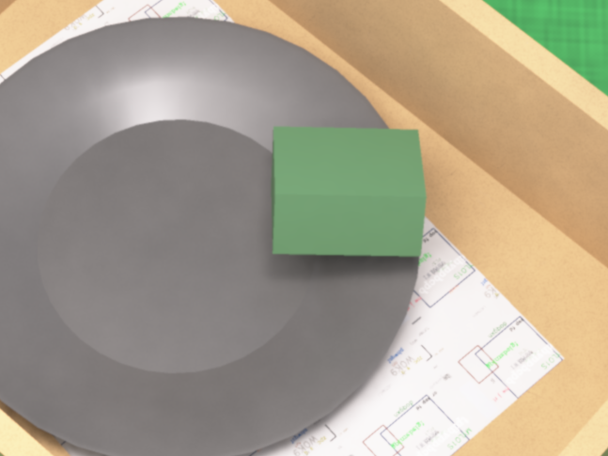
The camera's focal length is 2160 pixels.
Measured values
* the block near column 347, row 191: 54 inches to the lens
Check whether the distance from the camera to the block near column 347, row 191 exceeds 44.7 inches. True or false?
true

